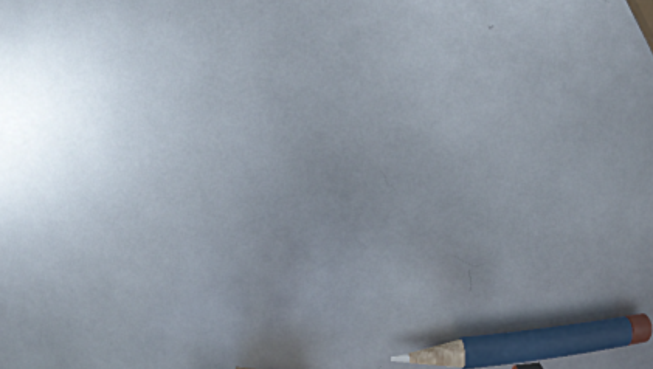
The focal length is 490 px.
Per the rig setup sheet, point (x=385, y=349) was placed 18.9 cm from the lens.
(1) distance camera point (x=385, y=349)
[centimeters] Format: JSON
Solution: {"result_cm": 18.9}
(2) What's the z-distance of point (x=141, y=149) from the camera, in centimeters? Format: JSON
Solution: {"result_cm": 16.8}
